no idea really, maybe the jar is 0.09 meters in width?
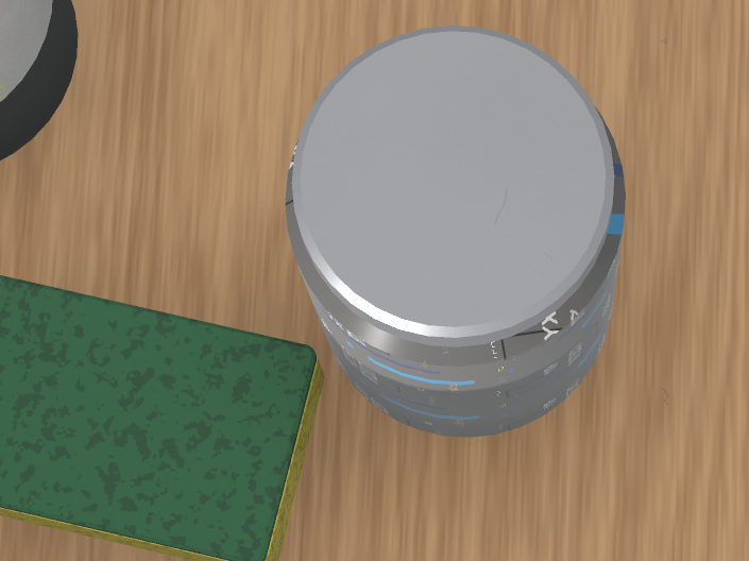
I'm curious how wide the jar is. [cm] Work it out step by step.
Distance from the camera ~ 60.9 cm
Endpoints: (286, 206), (620, 253)
Apparent size = sqrt((620 - 286)**2 + (253 - 206)**2) = 337 px
Focal length ~ 2660 px
Physical size = distance from the camera * apparent size / focal length = 60.9 * 337 / 2660 = 7.7 cm
